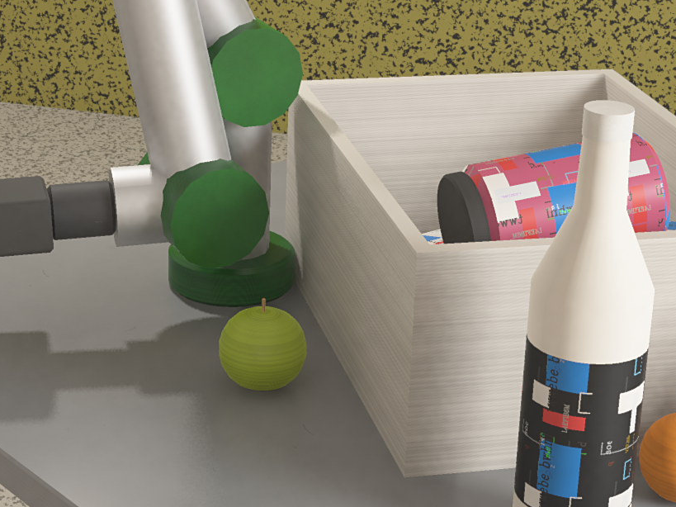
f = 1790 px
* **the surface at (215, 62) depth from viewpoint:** 1432mm
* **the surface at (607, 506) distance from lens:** 1132mm
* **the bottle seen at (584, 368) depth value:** 1092mm
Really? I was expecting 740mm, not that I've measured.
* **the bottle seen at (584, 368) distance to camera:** 1092mm
